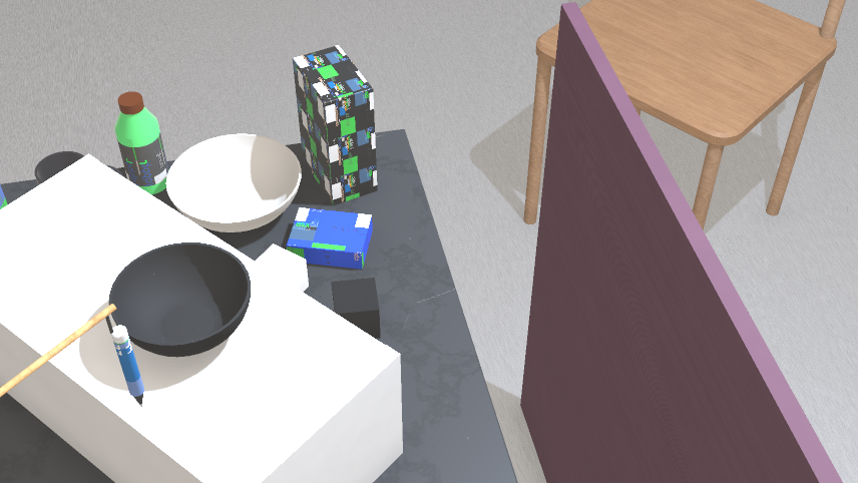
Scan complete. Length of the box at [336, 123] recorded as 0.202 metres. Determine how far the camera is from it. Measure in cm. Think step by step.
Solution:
Physical span = 20.2 cm, as given
Edges: (329, 47), (345, 200)
Span in pixels = √((345 - 329)² + (200 - 47)²) = 154 px
Focal length ≈ 1110 px
Depth = focal length · physical span / span in pixels = 1110 · 20.2 / 154 = 145.6 cm
